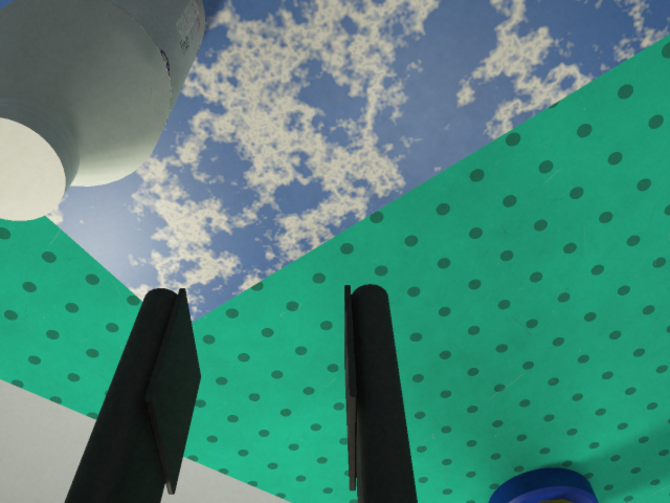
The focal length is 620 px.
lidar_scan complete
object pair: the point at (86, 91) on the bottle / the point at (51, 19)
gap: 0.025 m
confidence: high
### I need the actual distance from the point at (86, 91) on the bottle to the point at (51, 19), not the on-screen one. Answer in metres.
0.025 m

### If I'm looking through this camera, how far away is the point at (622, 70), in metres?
The depth is 0.325 m.

